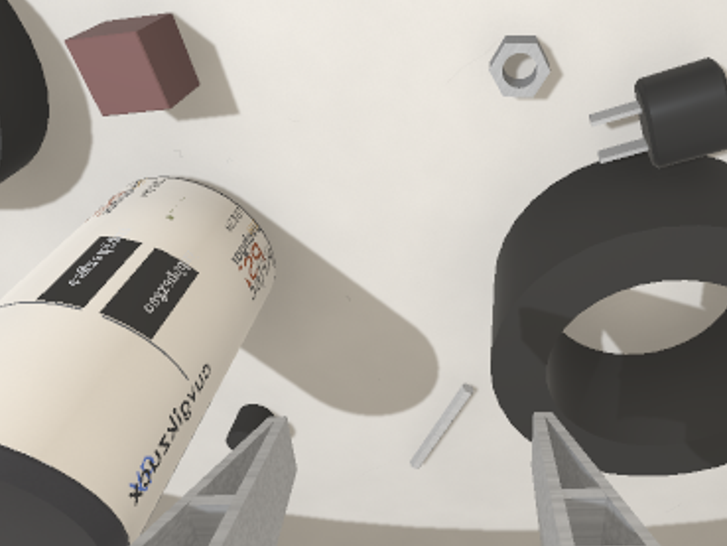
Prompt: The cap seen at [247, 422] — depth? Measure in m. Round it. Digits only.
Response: 0.3

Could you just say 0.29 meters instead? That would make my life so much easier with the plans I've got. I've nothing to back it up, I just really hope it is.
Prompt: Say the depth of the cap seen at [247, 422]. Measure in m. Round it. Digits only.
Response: 0.3

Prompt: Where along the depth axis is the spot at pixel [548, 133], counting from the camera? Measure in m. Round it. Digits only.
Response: 0.19

